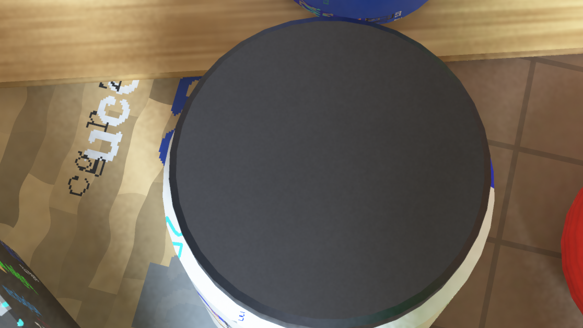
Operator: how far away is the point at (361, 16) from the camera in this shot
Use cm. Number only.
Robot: 42
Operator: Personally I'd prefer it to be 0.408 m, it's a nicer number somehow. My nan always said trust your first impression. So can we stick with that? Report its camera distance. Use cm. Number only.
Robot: 42
